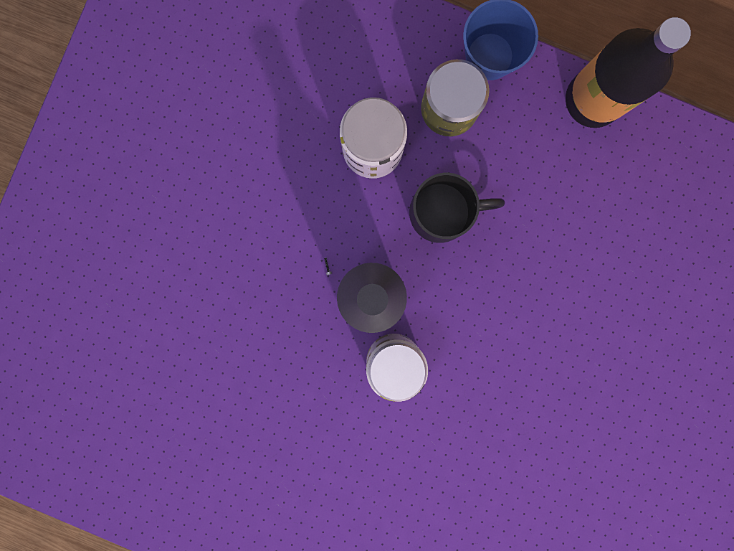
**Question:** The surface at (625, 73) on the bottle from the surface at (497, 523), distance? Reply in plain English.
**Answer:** I get 58 cm.

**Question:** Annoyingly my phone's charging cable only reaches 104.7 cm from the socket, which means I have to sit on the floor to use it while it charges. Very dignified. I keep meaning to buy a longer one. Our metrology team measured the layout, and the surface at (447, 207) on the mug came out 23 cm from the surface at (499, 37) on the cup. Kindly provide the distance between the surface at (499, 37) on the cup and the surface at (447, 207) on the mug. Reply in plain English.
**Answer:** That's given as 23 cm.

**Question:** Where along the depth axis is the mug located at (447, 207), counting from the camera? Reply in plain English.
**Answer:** The depth is 115 cm.

